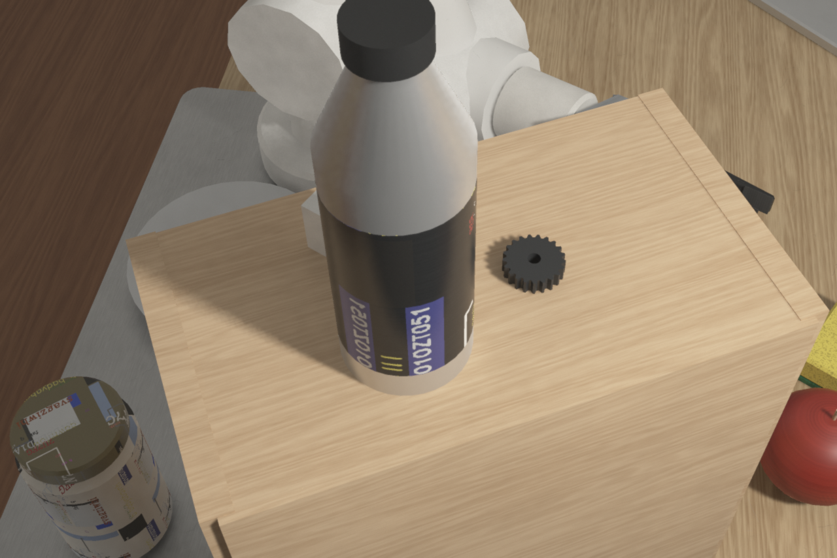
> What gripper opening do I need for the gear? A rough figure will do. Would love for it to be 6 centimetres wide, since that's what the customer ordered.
About 3 centimetres.
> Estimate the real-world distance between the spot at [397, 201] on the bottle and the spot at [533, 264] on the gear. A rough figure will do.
Somewhere around 14 centimetres.
